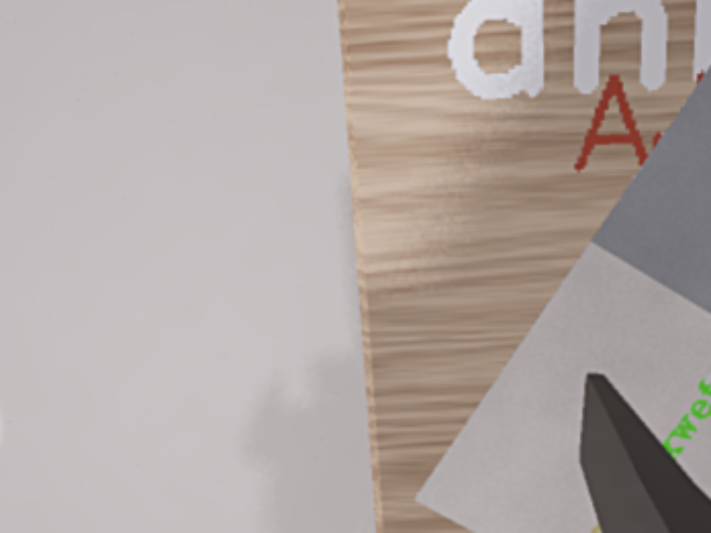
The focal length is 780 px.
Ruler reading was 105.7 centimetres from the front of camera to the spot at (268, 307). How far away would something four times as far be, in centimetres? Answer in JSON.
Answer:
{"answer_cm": 422.8}
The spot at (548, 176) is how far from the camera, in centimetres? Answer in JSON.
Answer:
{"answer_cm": 15.8}
